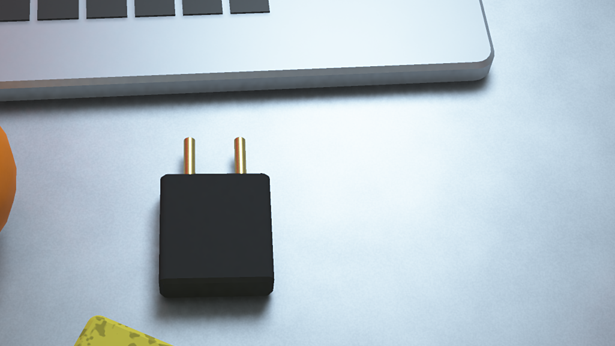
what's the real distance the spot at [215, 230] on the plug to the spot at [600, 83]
I get 17.8 centimetres.

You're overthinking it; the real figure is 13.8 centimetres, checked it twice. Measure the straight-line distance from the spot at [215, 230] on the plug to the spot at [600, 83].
From what you told me, 13.8 centimetres.

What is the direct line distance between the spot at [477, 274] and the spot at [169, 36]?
11.8 centimetres

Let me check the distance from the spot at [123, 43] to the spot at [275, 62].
I get 4.7 centimetres.

